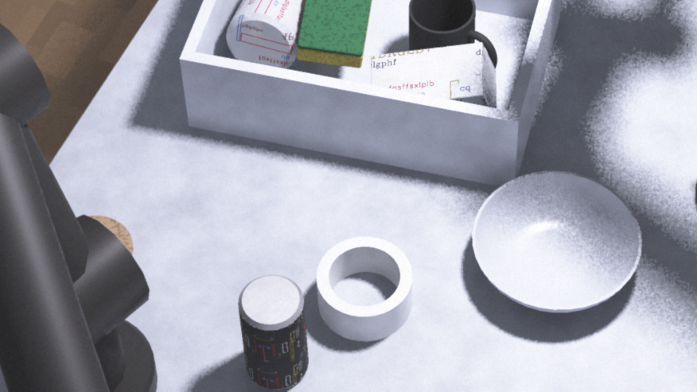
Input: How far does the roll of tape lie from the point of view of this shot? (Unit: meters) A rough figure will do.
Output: 2.2
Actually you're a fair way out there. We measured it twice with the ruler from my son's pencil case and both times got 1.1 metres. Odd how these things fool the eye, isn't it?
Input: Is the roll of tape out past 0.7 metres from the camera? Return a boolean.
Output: True
